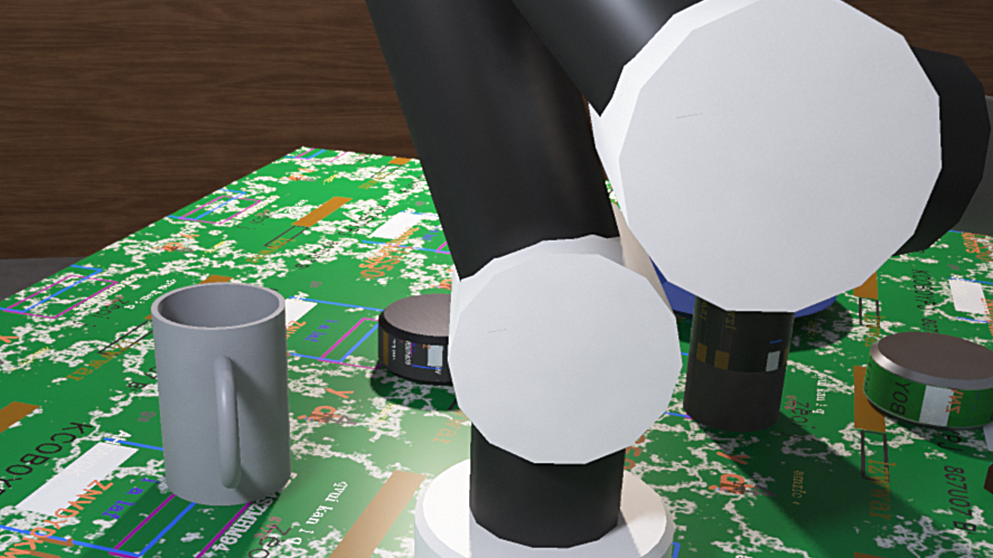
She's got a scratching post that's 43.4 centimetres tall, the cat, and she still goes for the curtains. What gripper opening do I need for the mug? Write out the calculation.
Depth ≈ 59.6 cm
Endpoints: (159, 397), (288, 389)
Apparent span = √((288 − 159)² + (397 − 389)²) = 129 px
Focal length ≈ 1150 px
True span = depth × apparent span ÷ focal length = 59.6 × 129 ÷ 1150 = 6.7 cm
